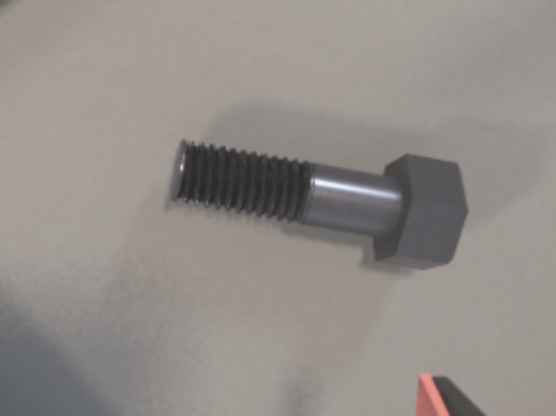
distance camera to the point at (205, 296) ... 23cm
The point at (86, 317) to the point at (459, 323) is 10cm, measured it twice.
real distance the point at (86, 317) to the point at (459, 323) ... 10cm
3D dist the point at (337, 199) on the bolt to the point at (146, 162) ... 5cm
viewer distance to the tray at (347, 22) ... 21cm
